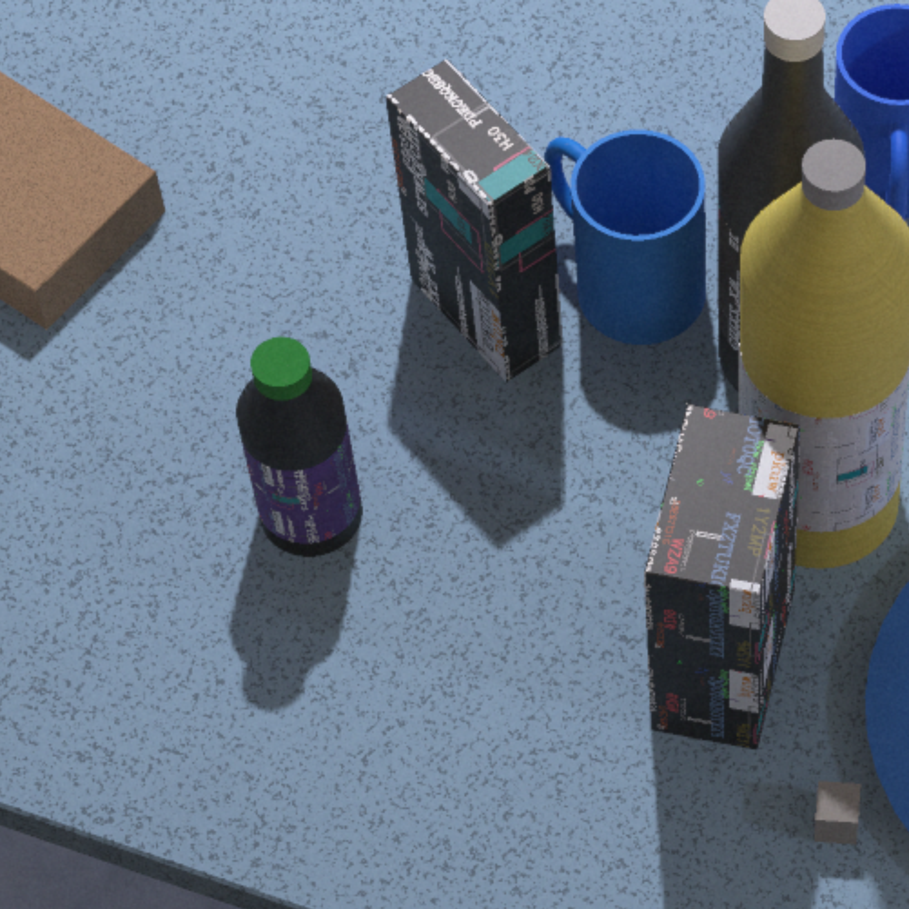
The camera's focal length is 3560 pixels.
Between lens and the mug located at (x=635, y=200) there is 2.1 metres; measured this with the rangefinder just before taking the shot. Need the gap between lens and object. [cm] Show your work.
Distance ≈ 210.0 cm, as given
There's nothing to calculate: the depth is 210.0 cm.
